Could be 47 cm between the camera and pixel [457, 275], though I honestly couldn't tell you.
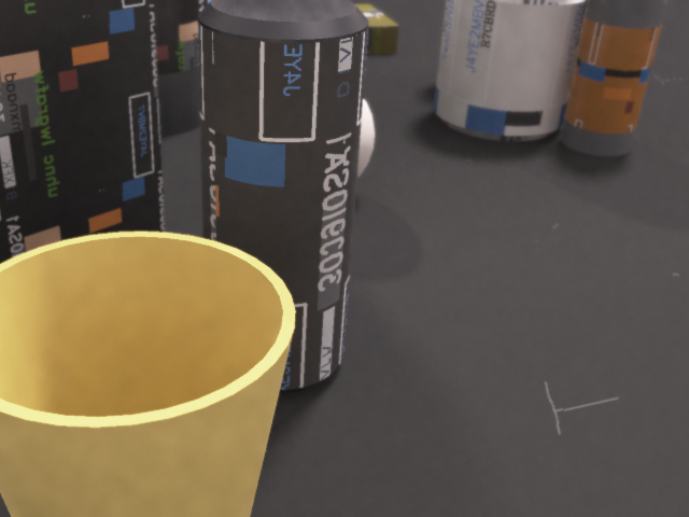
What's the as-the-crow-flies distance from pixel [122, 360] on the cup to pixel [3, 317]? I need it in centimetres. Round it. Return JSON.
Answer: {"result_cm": 4}
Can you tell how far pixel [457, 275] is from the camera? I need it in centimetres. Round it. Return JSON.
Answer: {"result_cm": 38}
